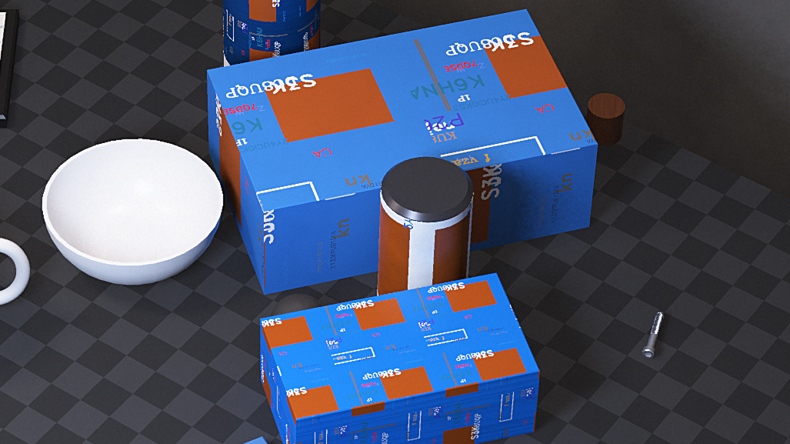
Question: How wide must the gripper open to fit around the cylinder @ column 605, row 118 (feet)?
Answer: 0.1 feet

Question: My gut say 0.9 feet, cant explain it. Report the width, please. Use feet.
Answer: 0.1 feet

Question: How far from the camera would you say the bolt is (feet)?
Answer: 7 feet

